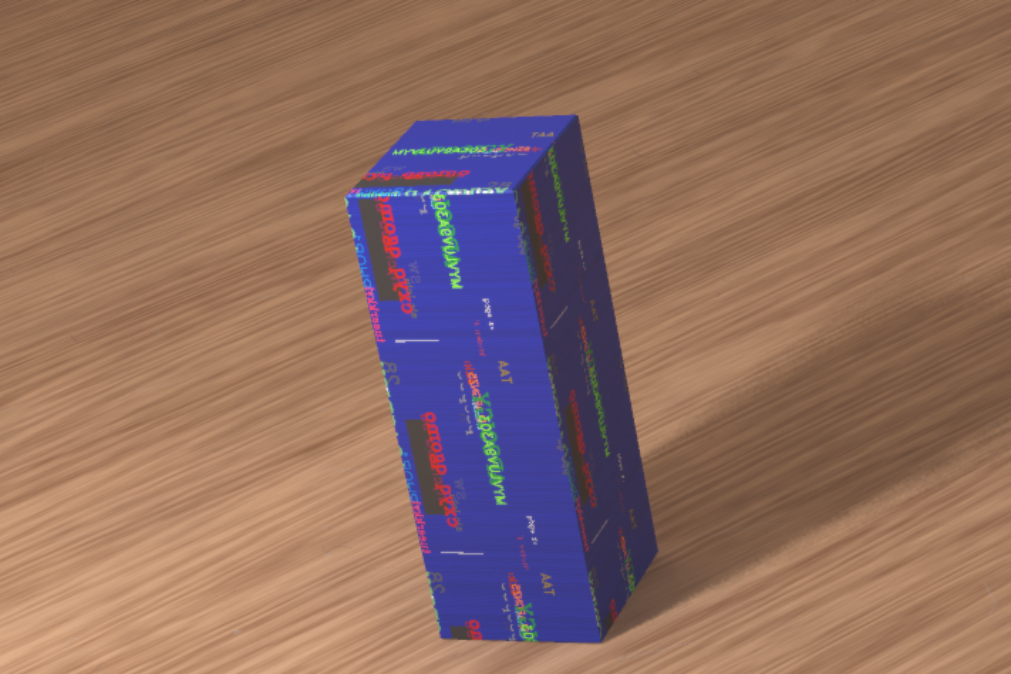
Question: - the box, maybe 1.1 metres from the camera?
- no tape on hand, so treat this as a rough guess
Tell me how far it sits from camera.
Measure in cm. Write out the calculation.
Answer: Physical size: about 20.6 cm
Opposite edges: (454, 120), (550, 641)
Size in pixels = sqrt((550 - 454)^2 + (641 - 120)^2) = 530 px
Focal length: about 3350 px
Depth = focal length * physical size / size in pixels = 3350 * 20.6 / 530 = 130.2 cm
